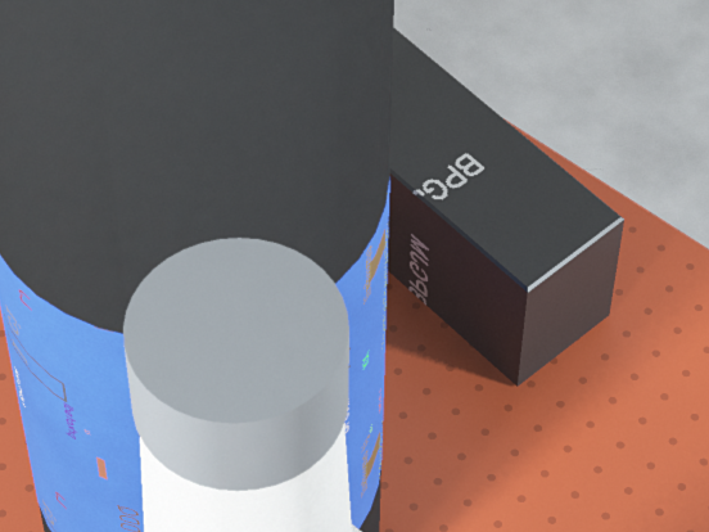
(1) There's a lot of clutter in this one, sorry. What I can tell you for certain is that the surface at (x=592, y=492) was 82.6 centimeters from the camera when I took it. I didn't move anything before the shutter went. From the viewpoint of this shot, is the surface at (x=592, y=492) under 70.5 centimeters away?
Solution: no
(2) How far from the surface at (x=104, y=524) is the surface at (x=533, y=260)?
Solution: 18.1 centimeters
